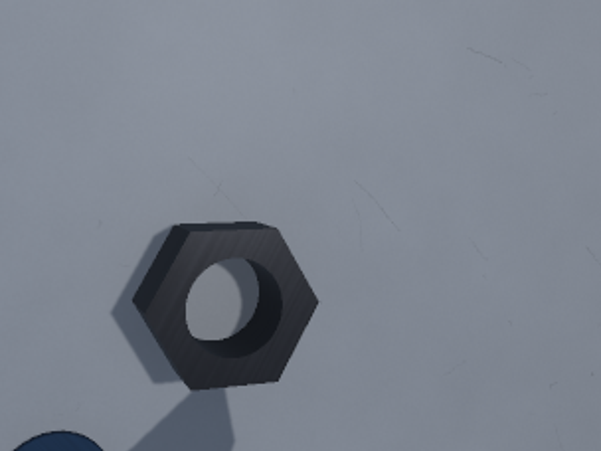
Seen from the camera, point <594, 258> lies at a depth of 23.2 cm.
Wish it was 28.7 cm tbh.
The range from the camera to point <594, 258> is 23.2 cm.
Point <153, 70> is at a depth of 18.9 cm.
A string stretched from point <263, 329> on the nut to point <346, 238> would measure 3.1 cm.
